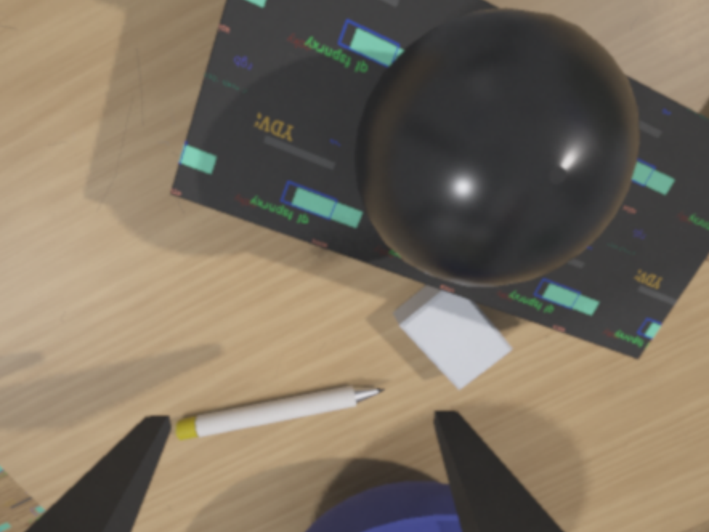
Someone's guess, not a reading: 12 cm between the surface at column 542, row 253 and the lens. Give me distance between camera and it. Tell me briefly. Around 9.9 cm.
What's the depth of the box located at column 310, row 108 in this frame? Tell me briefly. I'd estimate 14 cm.
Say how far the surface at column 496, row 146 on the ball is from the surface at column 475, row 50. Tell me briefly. Roughly 2 cm in a straight line.
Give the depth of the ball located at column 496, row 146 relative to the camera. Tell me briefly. The depth is 8.7 cm.
